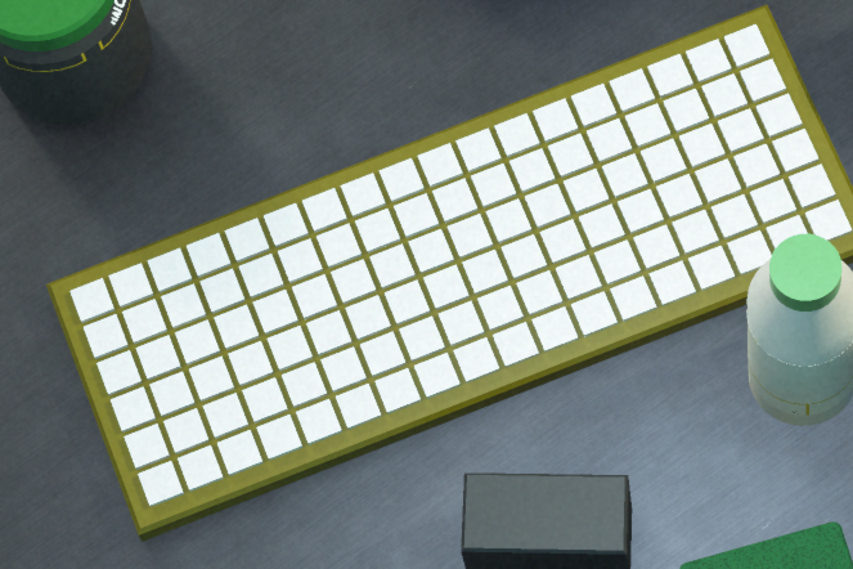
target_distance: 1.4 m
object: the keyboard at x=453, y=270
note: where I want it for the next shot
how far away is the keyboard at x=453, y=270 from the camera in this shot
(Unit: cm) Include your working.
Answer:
Actual span ≈ 13.1 cm
Edges: (412, 142), (511, 396)
Apparent span = √((511 − 412)² + (396 − 142)²) = 273 px
Focal length ≈ 3700 px
Depth = focal length × actual span ÷ apparent span = 3700 × 13.1 ÷ 273 = 177.5 cm
